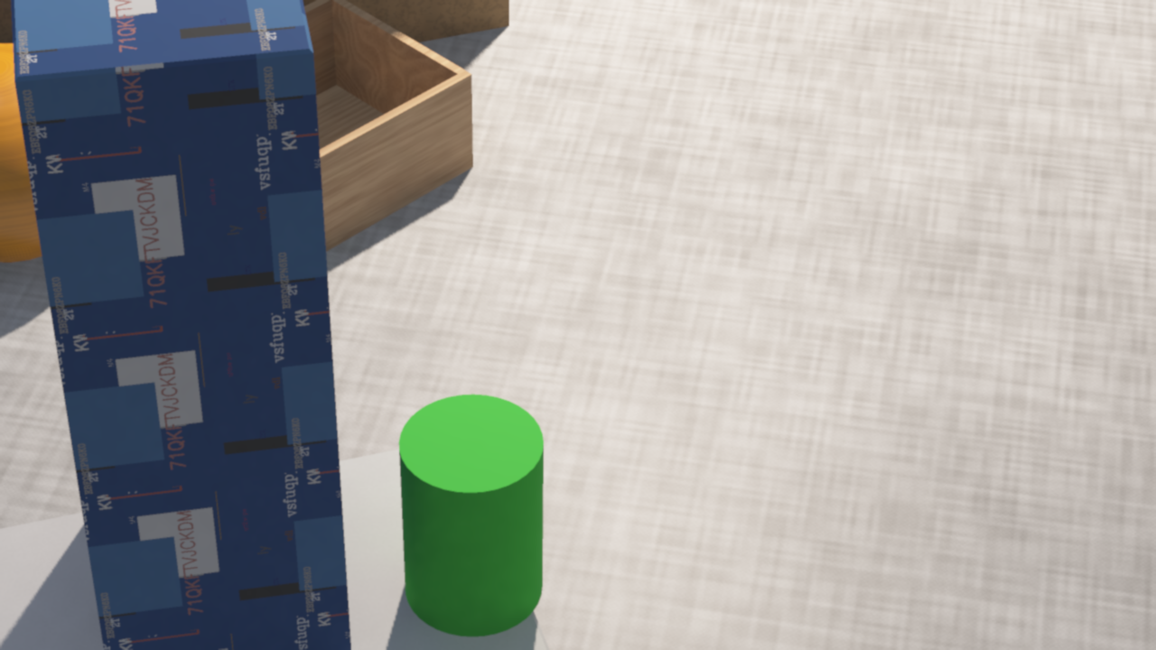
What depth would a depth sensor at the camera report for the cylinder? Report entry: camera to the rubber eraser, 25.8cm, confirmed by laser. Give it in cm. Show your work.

Physical span ≈ 6.6 cm
Edges: (471, 394), (471, 636)
Span in pixels = 636 − 394 = 242 px
Focal length ≈ 2510 px
Distance = focal length × physical span / span in pixels = 2510 × 6.6 / 242 = 68.5 cm
